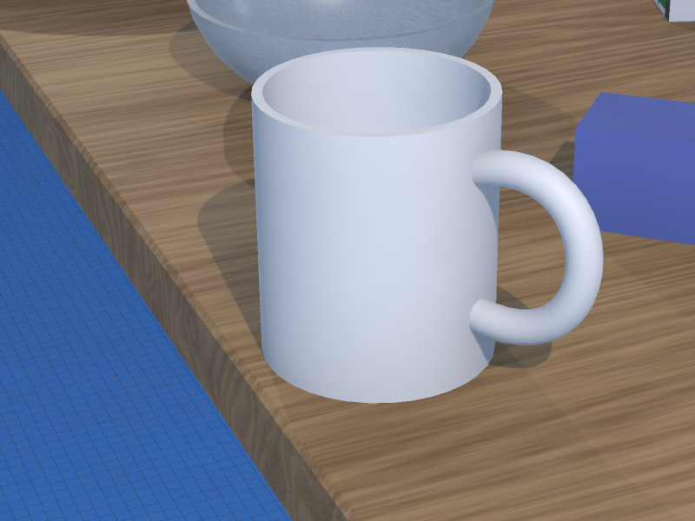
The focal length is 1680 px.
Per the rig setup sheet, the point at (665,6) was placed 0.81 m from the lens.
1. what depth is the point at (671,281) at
0.56 m
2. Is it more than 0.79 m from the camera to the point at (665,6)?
Yes
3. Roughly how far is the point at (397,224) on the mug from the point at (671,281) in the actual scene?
0.13 m
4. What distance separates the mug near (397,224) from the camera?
0.47 m
